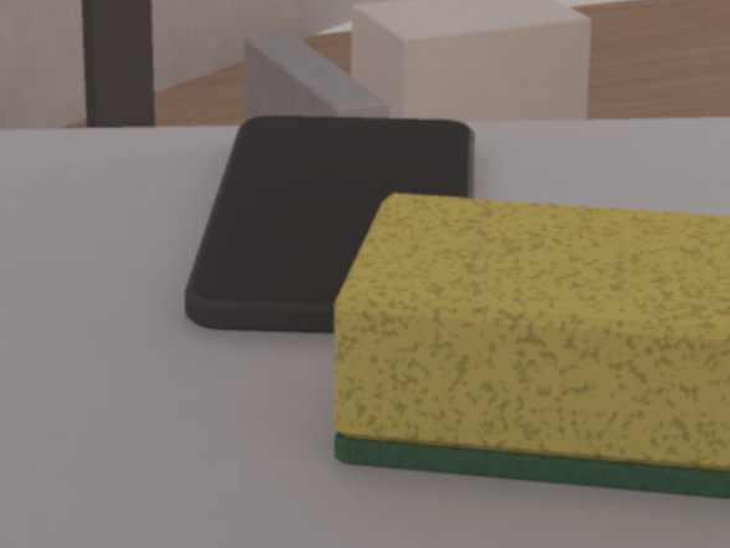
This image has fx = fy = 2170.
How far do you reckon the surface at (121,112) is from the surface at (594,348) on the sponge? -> 231.8 centimeters
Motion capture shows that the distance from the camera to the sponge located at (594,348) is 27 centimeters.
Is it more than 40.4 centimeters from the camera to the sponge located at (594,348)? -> no
